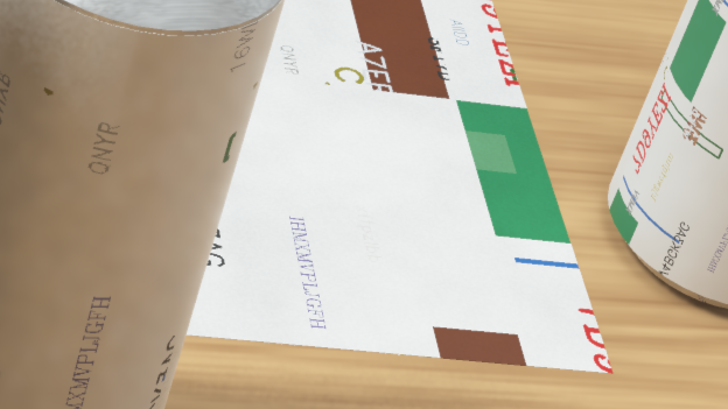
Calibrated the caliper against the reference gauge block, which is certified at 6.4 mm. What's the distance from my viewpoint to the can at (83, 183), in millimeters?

426 mm

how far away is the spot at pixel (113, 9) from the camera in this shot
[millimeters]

405 mm

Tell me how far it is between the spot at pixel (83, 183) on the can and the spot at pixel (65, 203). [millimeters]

6 mm

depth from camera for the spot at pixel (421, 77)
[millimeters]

649 mm

